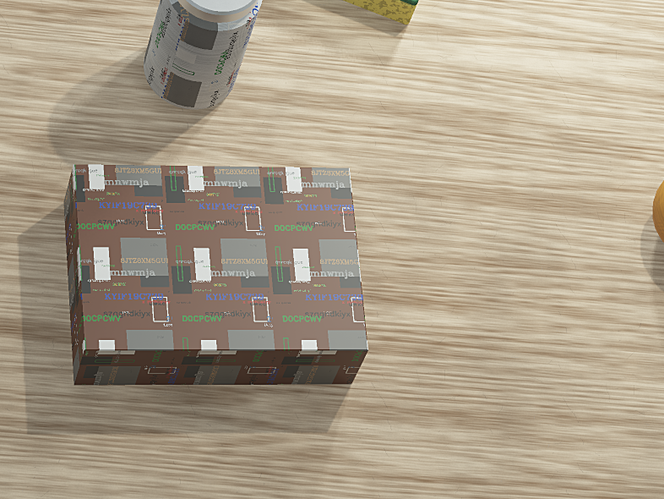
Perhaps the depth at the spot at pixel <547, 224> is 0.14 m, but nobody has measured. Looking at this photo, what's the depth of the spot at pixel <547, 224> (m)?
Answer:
~2.39 m.
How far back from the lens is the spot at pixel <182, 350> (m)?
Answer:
~2.21 m.
